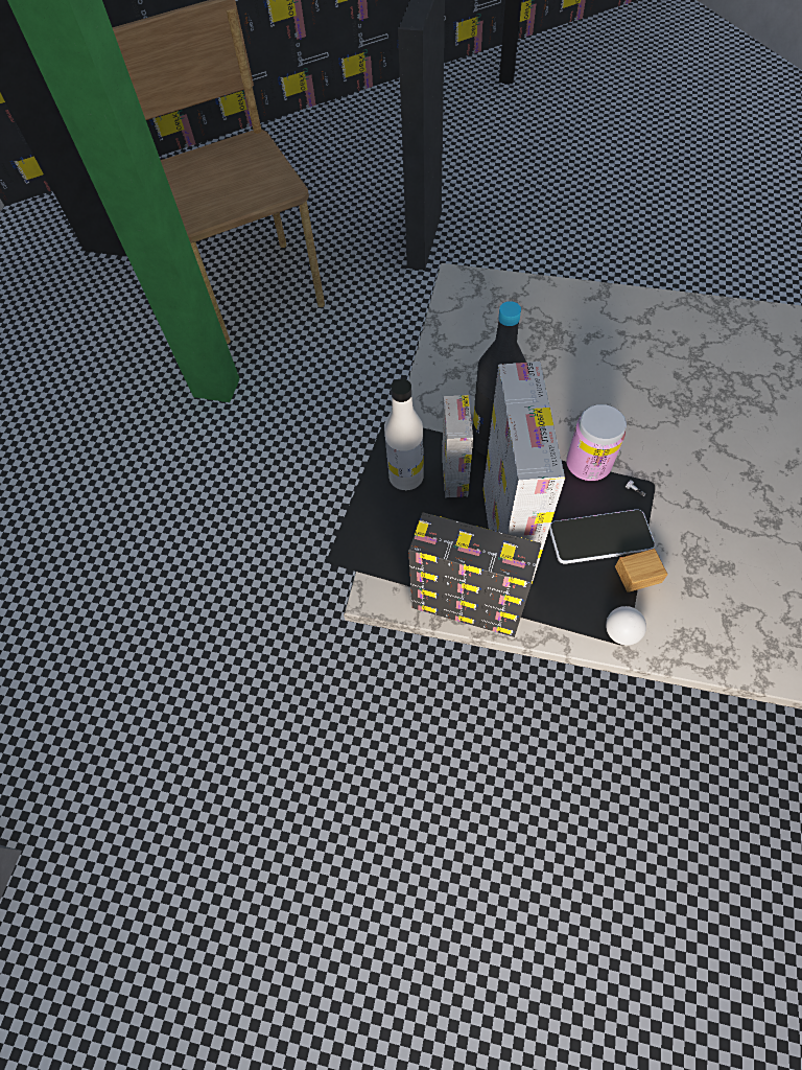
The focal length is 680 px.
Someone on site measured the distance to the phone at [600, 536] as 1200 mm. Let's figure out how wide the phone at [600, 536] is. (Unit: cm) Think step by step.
Depth = 120.0 cm (from the question)
Endpoints: (599, 515), (604, 557)
Apparent size = sqrt((604 - 599)^2 + (557 - 515)^2) = 42 px
Real size = depth * apparent size / focal length = 120.0 * 42 / 680 = 7.4 cm
